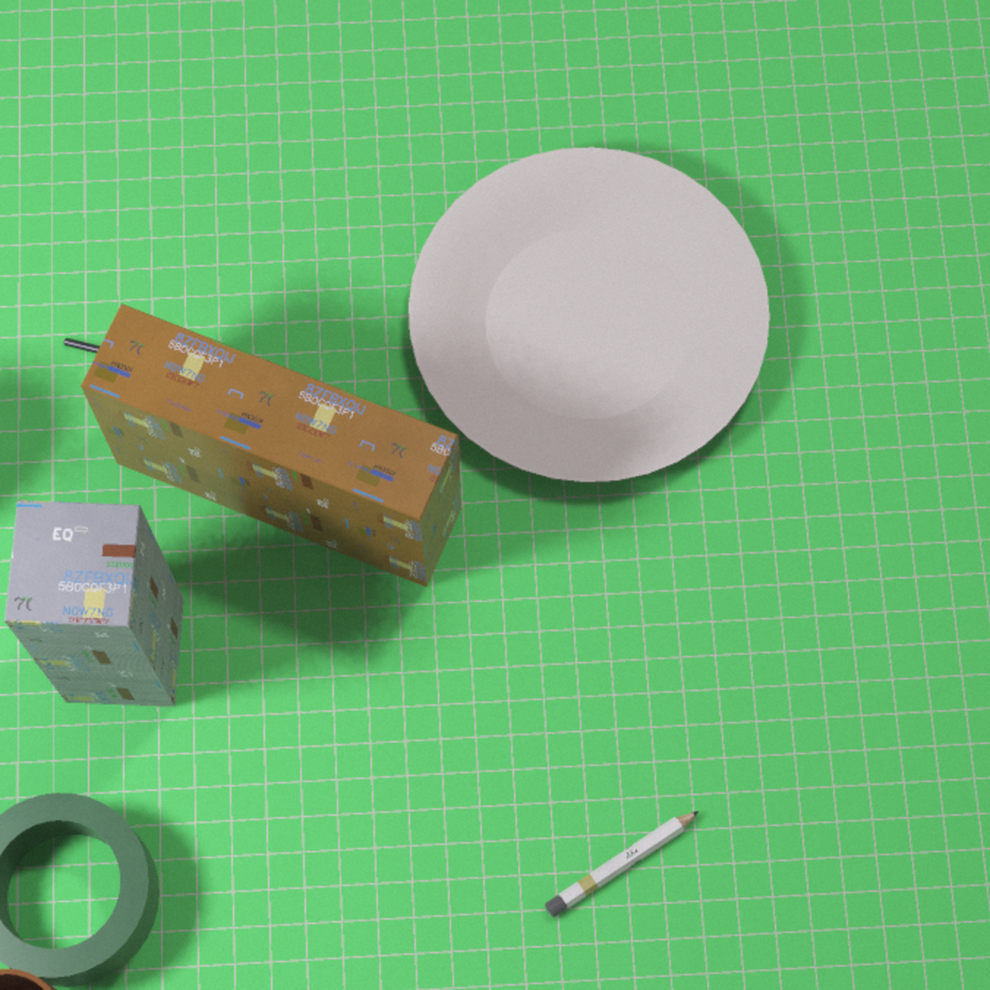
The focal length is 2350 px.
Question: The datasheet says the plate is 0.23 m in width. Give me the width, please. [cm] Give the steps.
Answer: True size ~ 23.0 cm (given)
No estimate is needed, so the answer is 23.0 cm.
